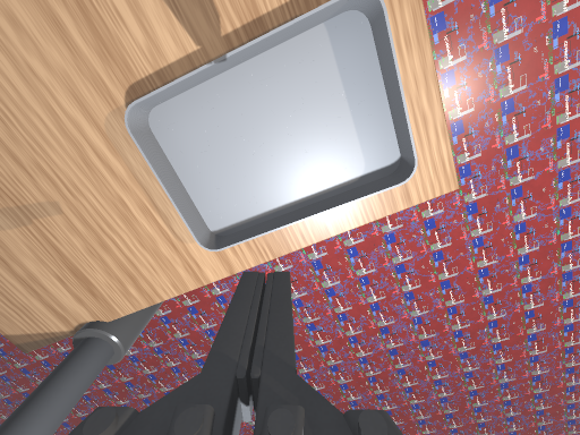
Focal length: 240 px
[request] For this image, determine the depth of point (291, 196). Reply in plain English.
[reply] Roughly 32.6 cm.
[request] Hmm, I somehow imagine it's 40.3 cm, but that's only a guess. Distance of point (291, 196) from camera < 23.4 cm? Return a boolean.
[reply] false
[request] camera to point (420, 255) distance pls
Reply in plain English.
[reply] Roughly 118.1 cm from the viewpoint.
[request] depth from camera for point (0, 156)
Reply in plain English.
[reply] The depth is 31.8 cm.
